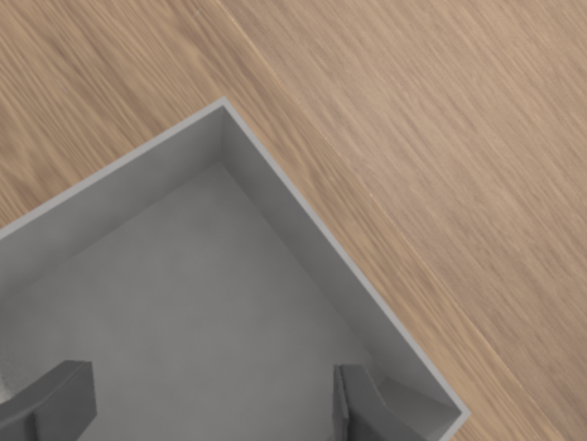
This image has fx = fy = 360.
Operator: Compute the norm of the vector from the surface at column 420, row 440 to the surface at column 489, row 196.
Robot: Approximately 62.1 inches
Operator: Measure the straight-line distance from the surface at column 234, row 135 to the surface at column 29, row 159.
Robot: Approximately 5.9 inches
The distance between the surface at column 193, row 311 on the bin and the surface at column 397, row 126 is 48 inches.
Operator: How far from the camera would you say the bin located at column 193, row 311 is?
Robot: Approximately 8.9 inches
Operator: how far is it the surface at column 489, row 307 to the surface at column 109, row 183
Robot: Approximately 53.3 inches
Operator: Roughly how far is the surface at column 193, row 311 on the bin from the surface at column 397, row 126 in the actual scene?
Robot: 48 inches
